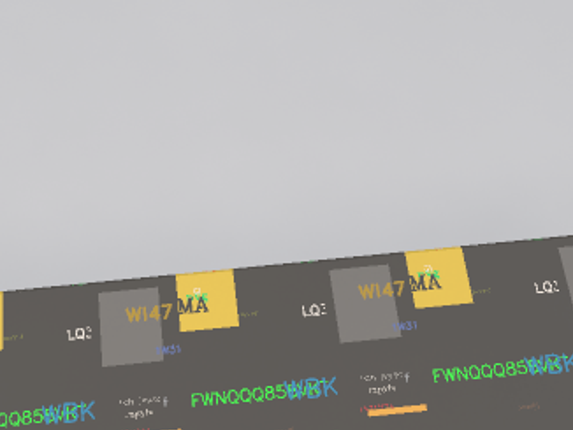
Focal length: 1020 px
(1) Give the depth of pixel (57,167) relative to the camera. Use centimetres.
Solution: 27.5 cm.
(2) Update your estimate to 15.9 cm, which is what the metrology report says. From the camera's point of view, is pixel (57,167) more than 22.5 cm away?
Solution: No.
